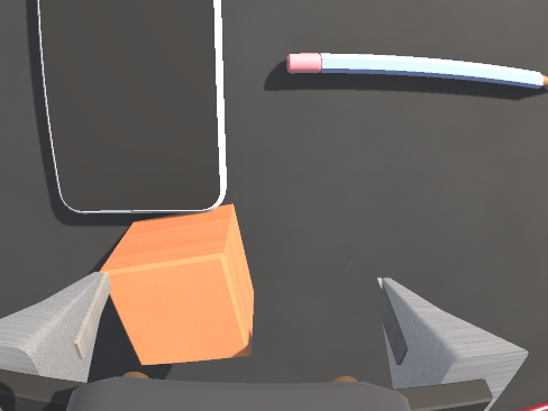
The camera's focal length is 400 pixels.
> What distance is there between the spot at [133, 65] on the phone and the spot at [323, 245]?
Approx. 11.4 cm
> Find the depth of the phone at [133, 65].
Approx. 14.2 cm
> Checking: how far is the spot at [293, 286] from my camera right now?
Approx. 19.1 cm
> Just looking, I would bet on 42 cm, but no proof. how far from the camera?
Approx. 19.1 cm
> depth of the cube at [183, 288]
Approx. 13.4 cm
